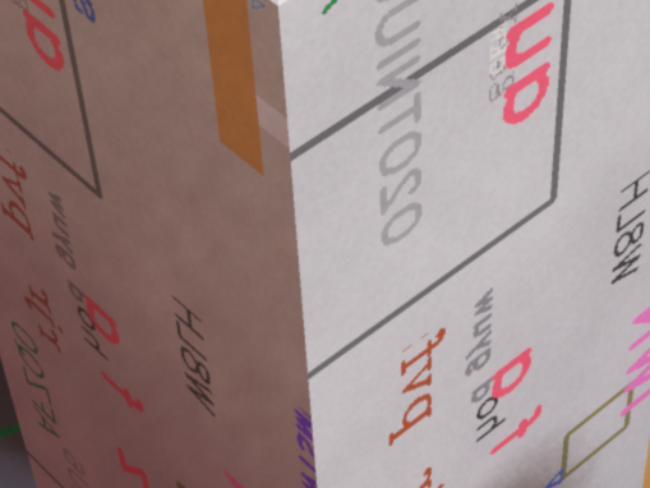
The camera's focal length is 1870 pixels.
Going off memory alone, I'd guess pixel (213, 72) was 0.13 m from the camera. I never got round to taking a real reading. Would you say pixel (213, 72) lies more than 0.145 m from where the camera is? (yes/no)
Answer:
Yes.
